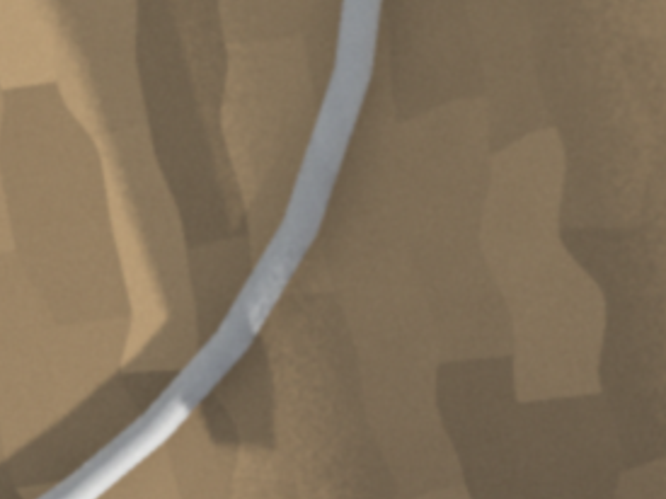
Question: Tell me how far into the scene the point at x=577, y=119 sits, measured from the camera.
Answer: 138 mm

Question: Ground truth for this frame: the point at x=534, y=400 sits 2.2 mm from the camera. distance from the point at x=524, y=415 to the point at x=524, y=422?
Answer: 1 mm

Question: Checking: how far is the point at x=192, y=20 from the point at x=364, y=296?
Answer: 46 mm

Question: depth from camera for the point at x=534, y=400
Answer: I think there's been a mix-up: it looks like 148 mm, not 2.2 mm.

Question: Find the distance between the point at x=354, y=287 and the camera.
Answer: 147 mm

